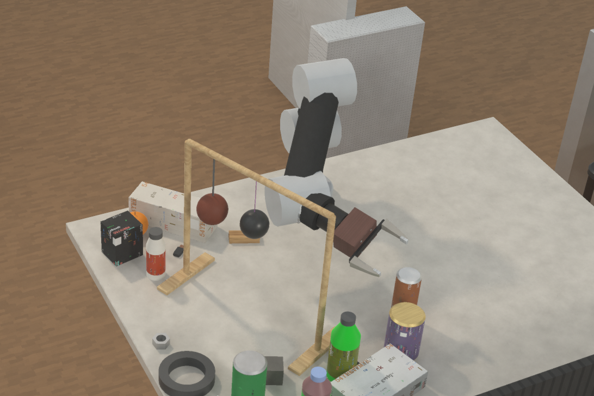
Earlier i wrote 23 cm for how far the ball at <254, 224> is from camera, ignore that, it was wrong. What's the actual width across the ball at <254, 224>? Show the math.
Depth ≈ 238.0 cm
Edge pixels: (240, 224), (268, 224)
Size in the image = 268 − 240 = 28 px
Focal length ≈ 1180 px
Actual size = depth × size in the image / focal length = 238.0 × 28 / 1180 = 5.6 cm
